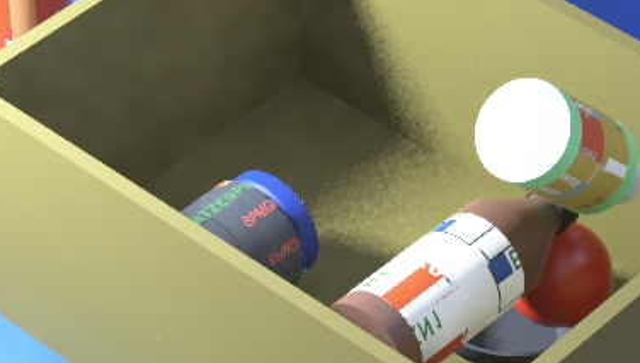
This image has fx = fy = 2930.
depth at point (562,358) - 1.52 metres
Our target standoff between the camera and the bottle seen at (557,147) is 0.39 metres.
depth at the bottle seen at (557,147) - 1.59 metres
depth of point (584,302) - 1.7 metres
